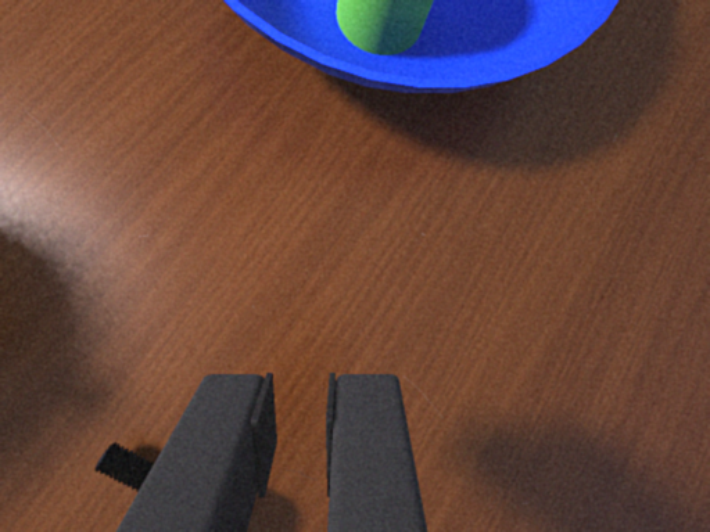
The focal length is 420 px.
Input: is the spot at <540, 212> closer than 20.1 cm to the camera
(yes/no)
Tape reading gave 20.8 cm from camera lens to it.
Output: No
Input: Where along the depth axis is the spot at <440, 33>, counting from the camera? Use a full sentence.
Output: The distance between the lens and the spot at <440, 33> is 21.2 cm.
